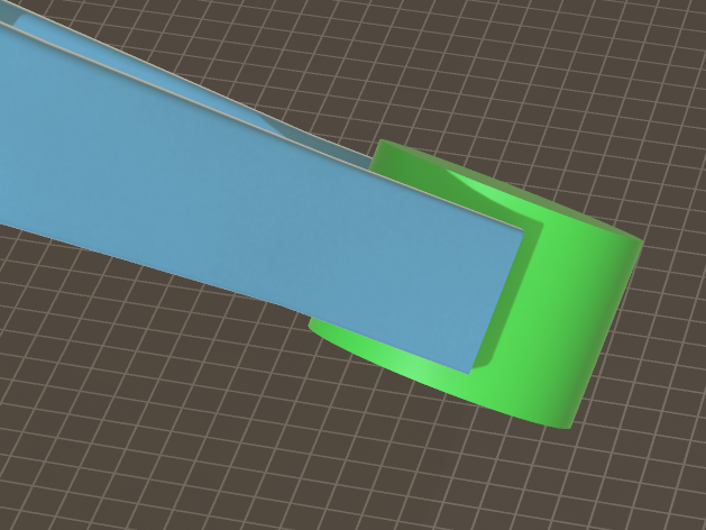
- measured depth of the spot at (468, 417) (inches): 74
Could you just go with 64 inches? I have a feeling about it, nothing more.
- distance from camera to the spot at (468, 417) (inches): 74
